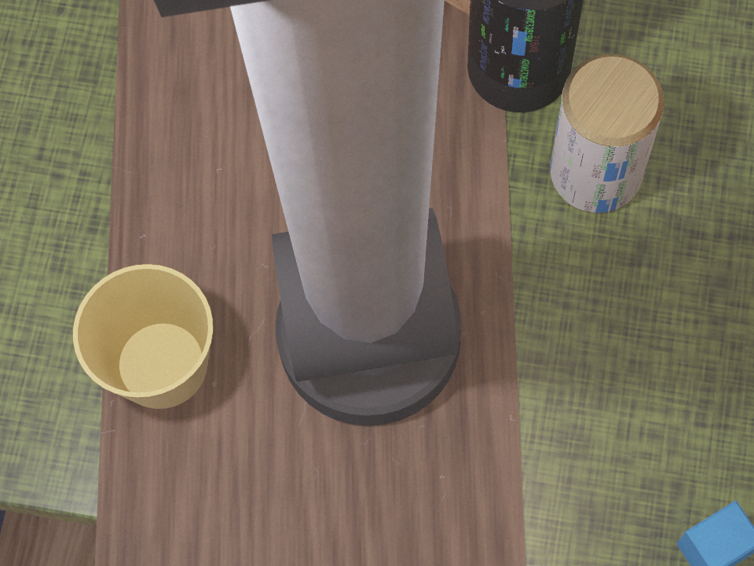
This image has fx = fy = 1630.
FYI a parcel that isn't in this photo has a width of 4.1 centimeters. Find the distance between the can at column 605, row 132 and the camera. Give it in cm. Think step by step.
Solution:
Real span: about 6.4 cm
Edge pixels: (556, 125), (653, 142)
Apparent span = sqrt((653 - 556)^2 + (142 - 125)^2) = 98 px
Depth = focal length * real span / apparent span = 1630 * 6.4 / 98 = 106.4 cm
